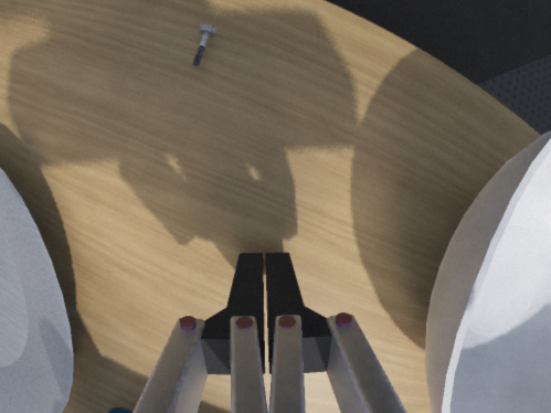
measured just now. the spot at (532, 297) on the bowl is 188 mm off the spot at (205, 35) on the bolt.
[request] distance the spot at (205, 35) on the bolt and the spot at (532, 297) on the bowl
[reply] 188 mm
